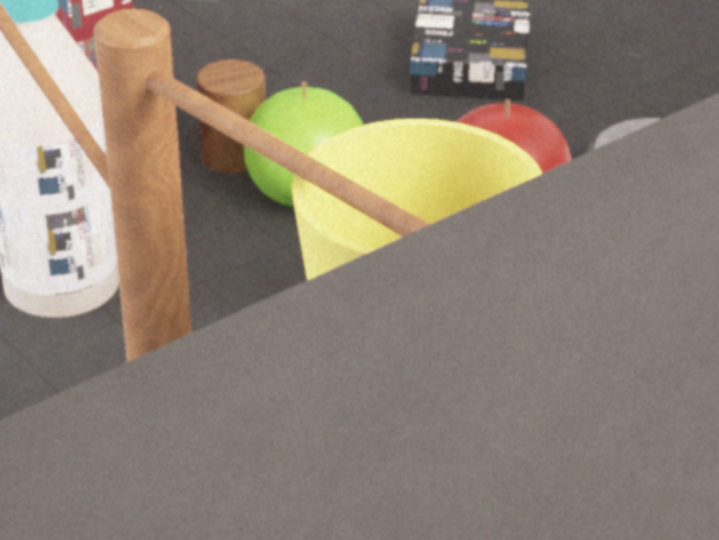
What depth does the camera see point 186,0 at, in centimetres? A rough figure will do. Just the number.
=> 129
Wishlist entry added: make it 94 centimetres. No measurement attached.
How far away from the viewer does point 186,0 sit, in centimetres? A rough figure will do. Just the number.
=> 129
